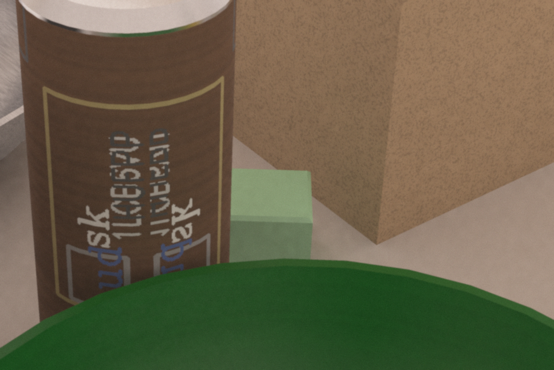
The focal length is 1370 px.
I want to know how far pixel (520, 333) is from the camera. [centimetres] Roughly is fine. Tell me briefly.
Relative to the camera, pixel (520, 333) sits at a depth of 34 centimetres.
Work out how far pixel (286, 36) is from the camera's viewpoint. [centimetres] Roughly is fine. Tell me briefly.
In camera coordinates, pixel (286, 36) has a depth of 46 centimetres.
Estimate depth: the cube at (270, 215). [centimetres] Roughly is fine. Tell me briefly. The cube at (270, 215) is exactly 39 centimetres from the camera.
Seen from the camera, the cube at (270, 215) lies at a depth of 39 centimetres.
